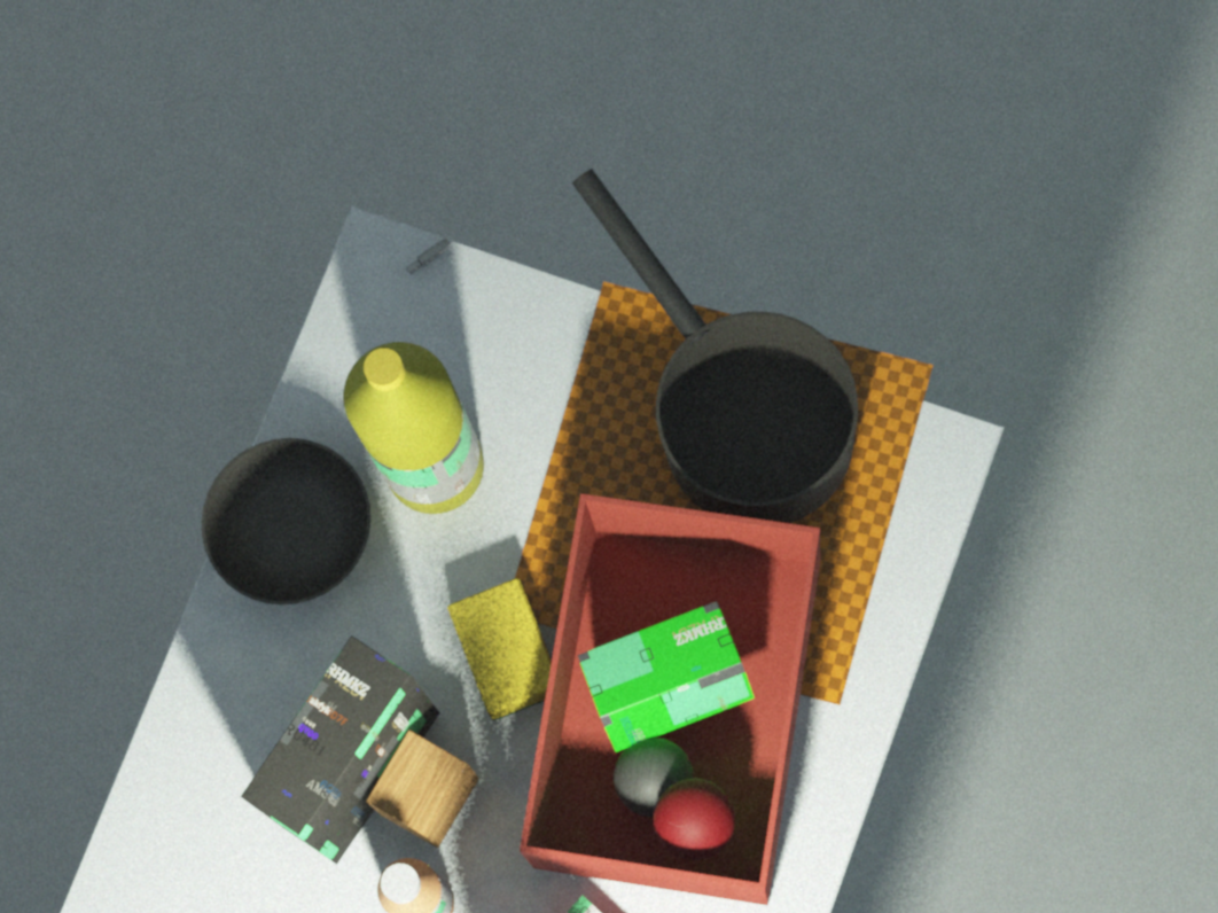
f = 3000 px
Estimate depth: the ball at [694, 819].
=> 2.43 m
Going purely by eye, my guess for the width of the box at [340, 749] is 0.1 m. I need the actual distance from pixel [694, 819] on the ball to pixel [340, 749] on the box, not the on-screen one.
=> 0.29 m
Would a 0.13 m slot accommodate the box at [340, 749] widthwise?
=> no
